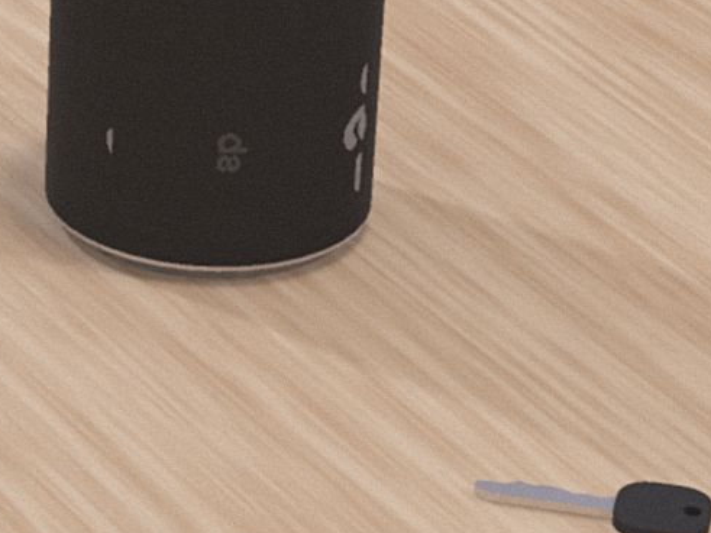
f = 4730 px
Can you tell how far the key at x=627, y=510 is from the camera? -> 96.2 centimetres.
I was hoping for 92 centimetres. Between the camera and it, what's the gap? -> 96.2 centimetres.
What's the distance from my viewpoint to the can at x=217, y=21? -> 101.5 centimetres.
